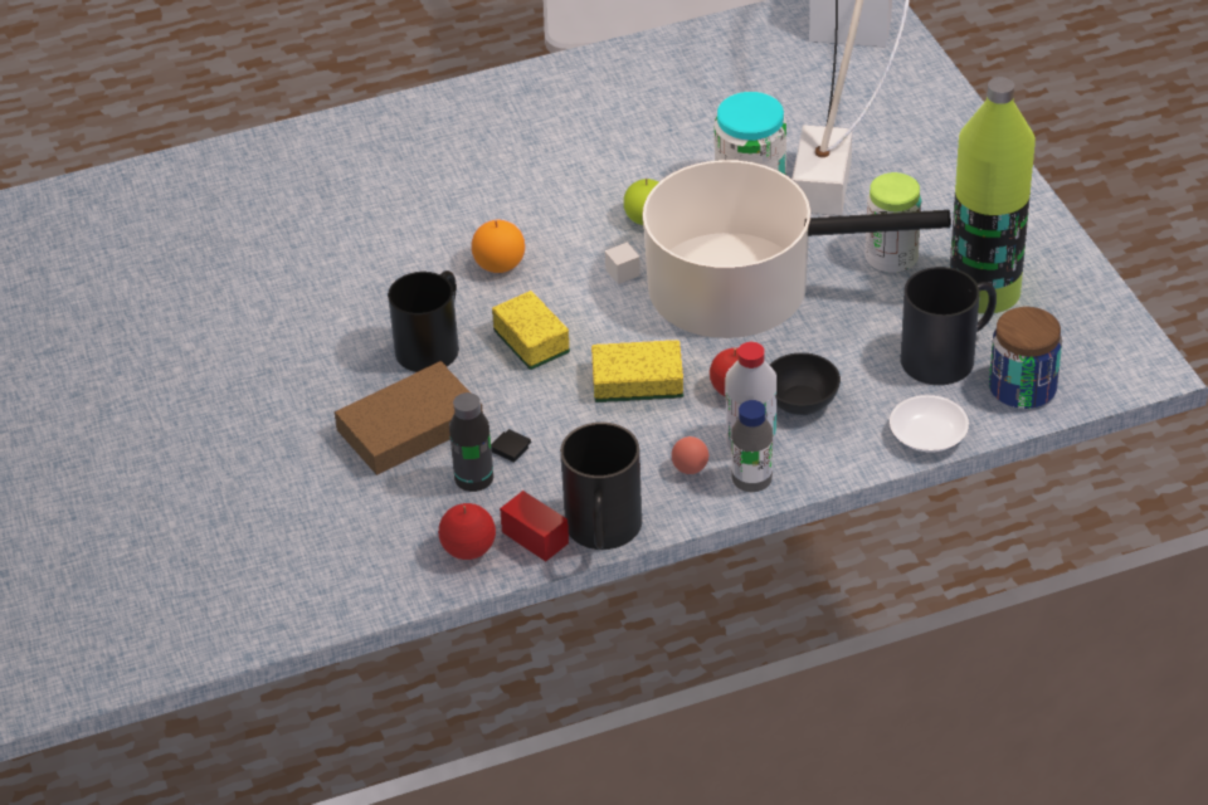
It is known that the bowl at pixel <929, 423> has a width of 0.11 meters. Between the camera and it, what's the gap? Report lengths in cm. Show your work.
Physical size ≈ 11.0 cm (your figure)
Edge pixels: (890, 423), (968, 423)
Size in pixels = 968 − 890 = 78 px
Focal length ≈ 2710 px
Depth = focal length × physical size ÷ size in pixels = 2710 × 11.0 ÷ 78 = 382.2 cm
